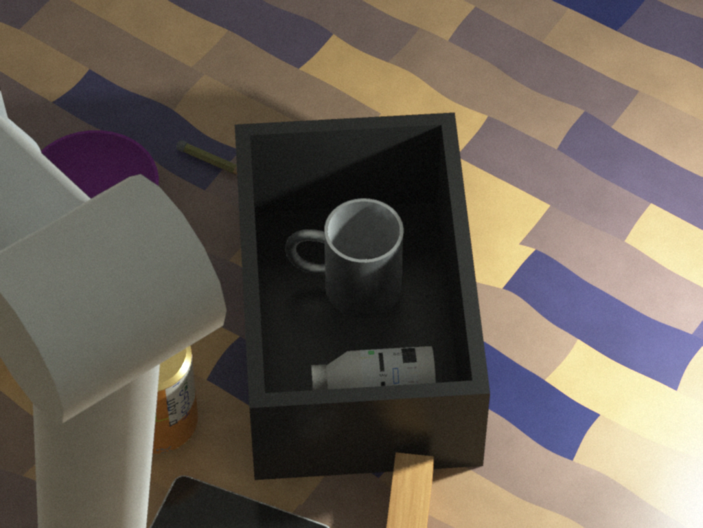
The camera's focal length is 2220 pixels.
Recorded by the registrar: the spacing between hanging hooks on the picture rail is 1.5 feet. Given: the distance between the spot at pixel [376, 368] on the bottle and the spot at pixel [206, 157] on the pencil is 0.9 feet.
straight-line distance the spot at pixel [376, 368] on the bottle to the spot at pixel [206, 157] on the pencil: 0.9 feet
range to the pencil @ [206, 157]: 6.1 feet
